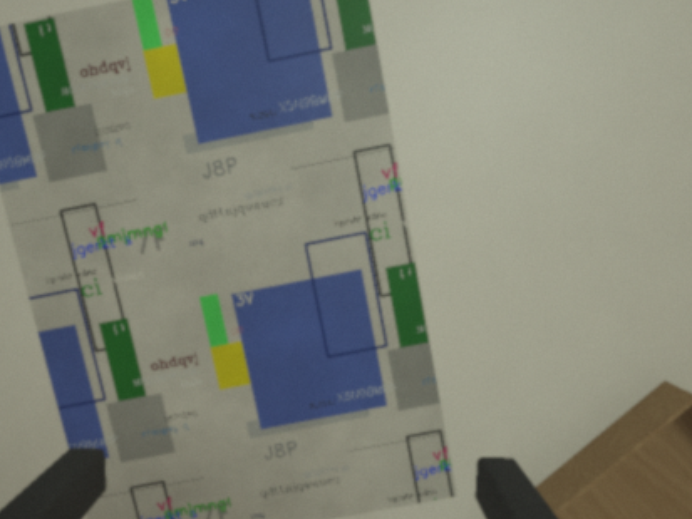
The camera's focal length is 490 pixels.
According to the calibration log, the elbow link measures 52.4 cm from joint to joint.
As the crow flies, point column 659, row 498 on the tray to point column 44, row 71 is 40.6 cm.
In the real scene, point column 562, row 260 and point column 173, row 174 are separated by 21.3 cm, point to point.
